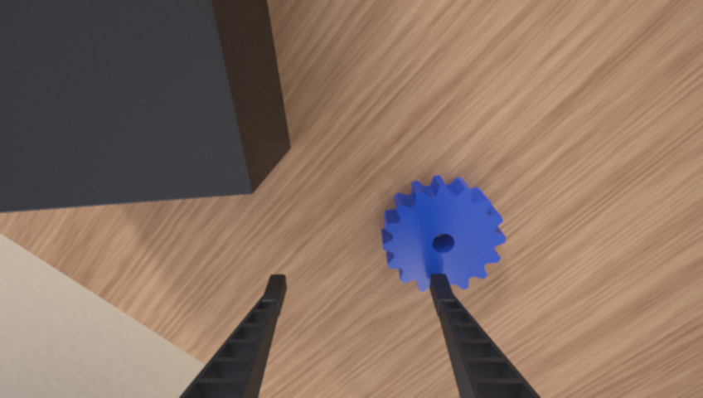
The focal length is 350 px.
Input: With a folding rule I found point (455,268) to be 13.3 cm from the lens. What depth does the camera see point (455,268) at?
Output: 13.3 cm
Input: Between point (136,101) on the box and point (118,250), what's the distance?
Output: 9.9 cm
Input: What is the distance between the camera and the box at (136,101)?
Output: 7.9 cm
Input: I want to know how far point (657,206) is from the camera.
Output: 13.4 cm
